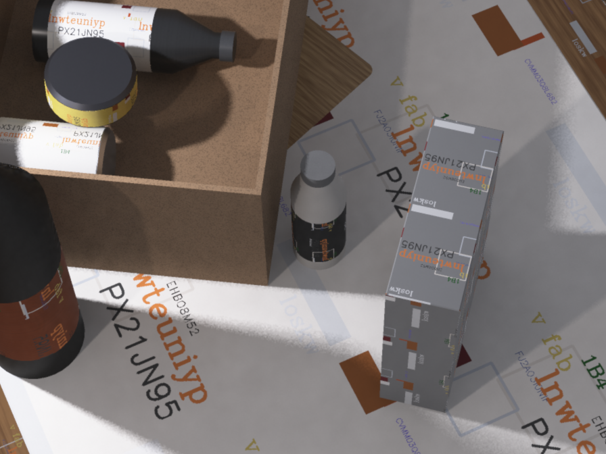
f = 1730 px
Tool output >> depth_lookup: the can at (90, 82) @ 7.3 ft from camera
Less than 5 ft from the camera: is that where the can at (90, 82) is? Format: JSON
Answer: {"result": false}
